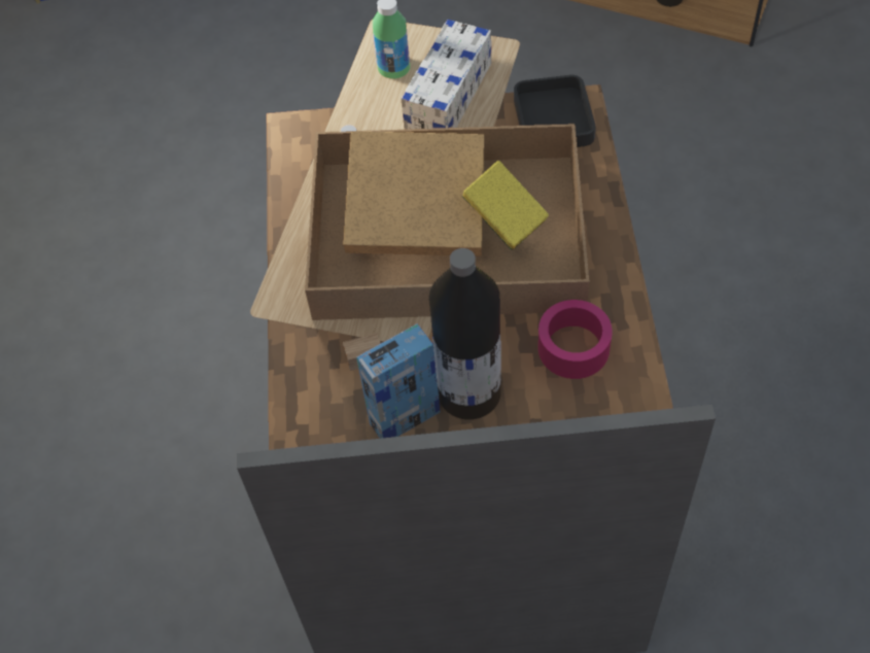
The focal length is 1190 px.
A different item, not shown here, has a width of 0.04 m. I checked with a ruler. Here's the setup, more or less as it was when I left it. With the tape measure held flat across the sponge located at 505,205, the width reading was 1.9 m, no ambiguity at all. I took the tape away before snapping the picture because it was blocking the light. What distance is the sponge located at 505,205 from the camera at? around 1.71 m
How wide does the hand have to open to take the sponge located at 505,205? Roughly 0.07 m. The 1.9 m figure must have the wrong number or unit.
